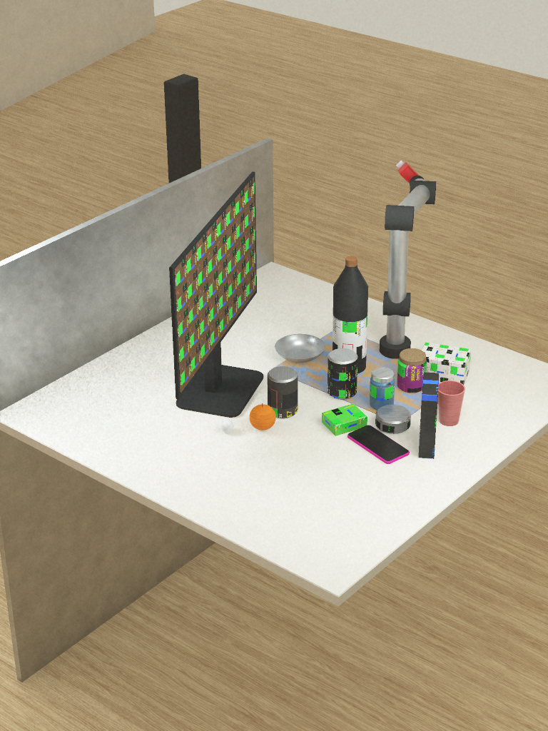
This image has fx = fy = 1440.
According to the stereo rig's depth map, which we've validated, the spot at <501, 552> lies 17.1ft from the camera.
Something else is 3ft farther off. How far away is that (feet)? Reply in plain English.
Going by the figure you gave, it's 20.1ft.
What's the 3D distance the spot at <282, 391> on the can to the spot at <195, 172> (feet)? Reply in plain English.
Straight line: 2.8ft.
